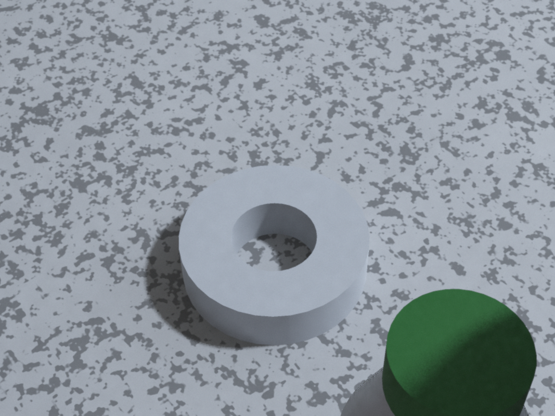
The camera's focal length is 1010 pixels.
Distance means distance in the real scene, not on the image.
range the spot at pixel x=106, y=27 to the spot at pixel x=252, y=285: 17.9 cm
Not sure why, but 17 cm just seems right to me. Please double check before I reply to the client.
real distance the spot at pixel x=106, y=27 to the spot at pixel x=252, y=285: 17.9 cm
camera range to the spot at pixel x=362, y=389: 23.6 cm
